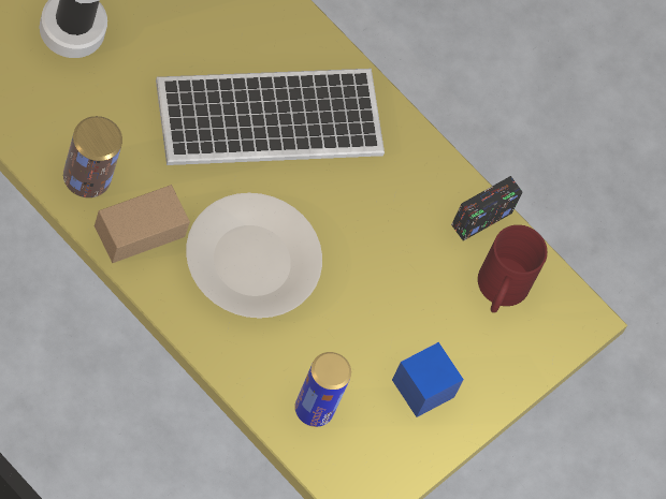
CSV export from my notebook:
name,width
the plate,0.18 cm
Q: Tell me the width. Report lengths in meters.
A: About 0.18 metres, going by the photo. Is 0.18 cm a typo?
